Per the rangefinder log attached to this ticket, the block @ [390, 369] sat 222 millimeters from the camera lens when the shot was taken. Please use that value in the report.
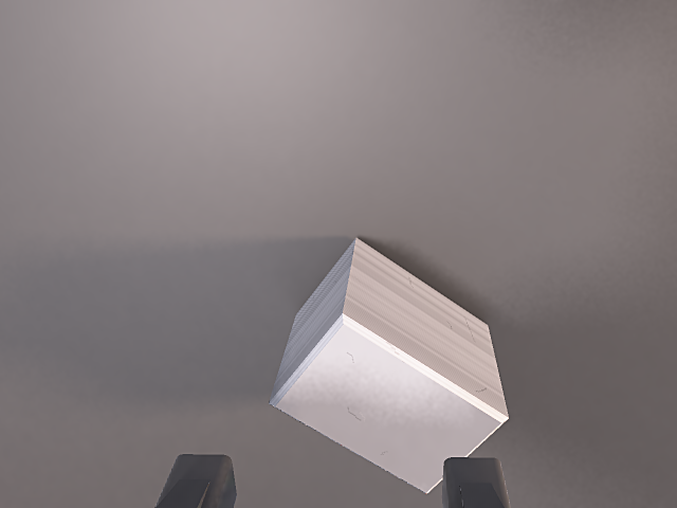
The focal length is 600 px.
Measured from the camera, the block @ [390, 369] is 222 millimeters away.
